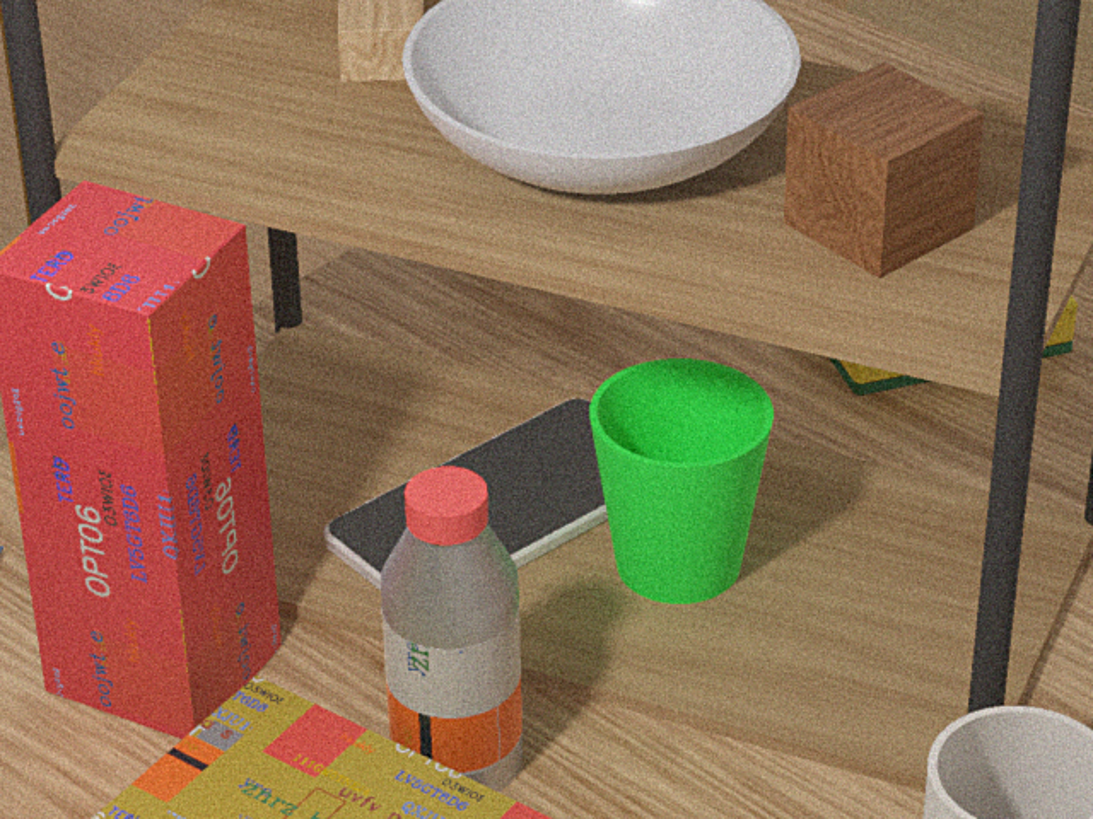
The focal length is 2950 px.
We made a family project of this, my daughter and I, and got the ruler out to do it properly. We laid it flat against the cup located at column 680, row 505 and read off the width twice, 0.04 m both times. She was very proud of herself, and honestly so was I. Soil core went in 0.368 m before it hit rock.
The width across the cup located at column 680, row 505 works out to 0.04 m.
